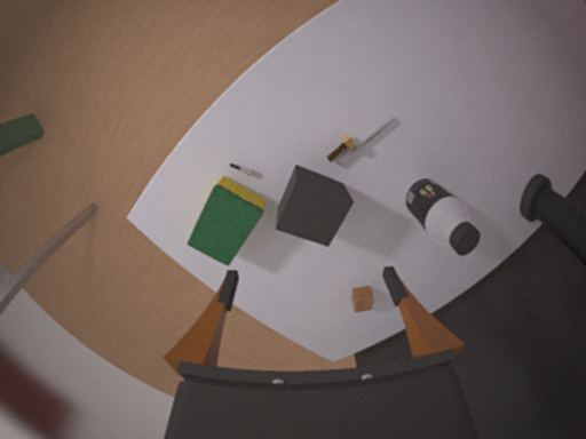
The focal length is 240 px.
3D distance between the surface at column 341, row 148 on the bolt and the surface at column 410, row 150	8.7 cm.
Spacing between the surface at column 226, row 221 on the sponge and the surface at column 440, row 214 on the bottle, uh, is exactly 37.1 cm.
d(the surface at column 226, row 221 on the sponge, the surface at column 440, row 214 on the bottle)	37.1 cm.
